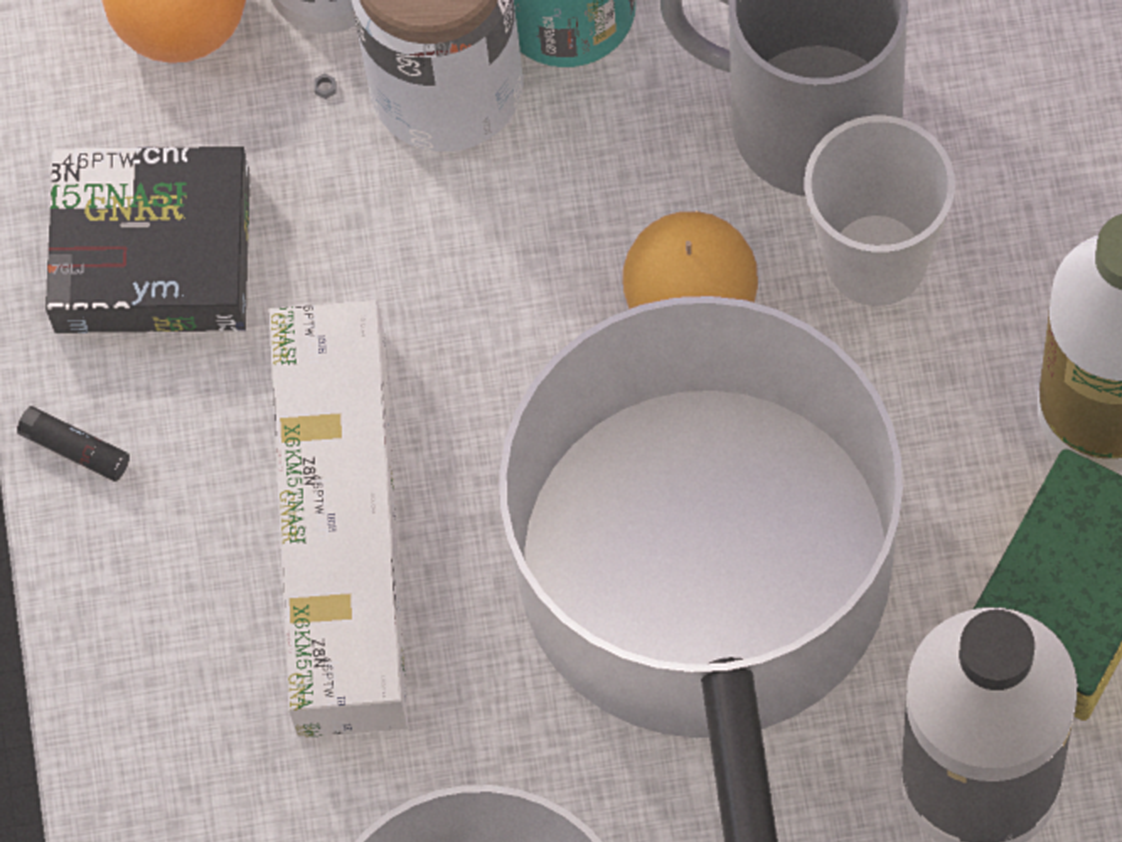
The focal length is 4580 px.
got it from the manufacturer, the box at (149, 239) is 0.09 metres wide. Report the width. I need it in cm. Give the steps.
Actual size ≈ 9.0 cm (given)
There's nothing to calculate: the width is 9.0 cm.
